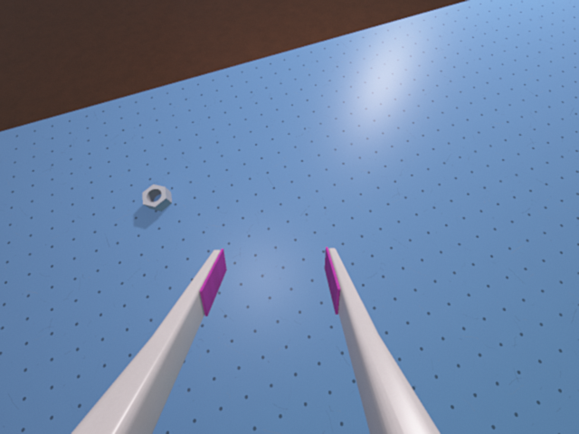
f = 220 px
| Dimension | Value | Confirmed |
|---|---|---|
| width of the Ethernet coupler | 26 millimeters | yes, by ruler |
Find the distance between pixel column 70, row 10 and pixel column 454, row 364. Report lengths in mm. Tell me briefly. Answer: About 2791 millimeters.
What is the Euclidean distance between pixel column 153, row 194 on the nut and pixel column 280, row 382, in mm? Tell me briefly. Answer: Around 238 millimeters.
